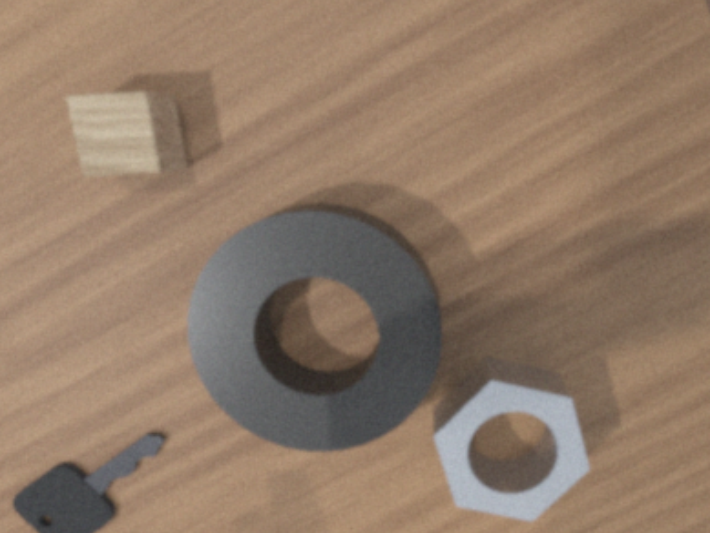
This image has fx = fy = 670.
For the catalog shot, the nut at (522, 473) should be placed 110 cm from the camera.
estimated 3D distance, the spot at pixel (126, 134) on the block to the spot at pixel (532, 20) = 10.3 cm
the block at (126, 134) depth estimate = 17.2 cm
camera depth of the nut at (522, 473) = 18.6 cm
